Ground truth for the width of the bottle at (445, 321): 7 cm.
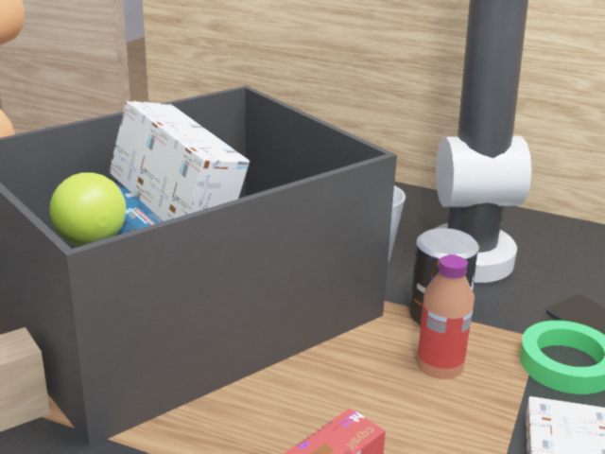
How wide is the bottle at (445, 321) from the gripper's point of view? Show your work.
True span = 7.0 cm (given)
So the width is 7.0 cm.
